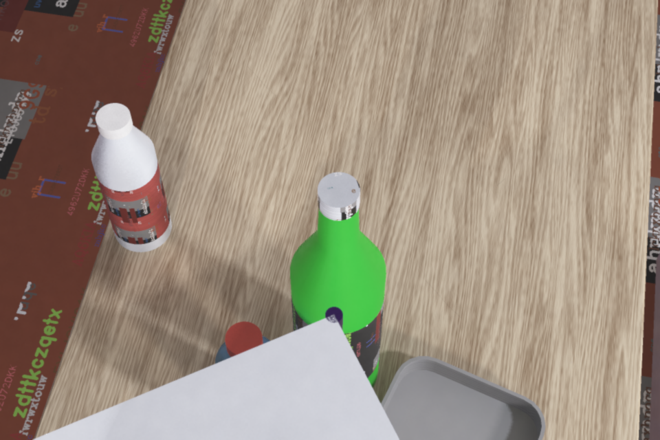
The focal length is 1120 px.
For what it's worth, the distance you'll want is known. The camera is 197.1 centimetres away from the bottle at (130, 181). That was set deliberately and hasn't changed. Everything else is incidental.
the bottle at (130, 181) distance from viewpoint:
197.1 centimetres
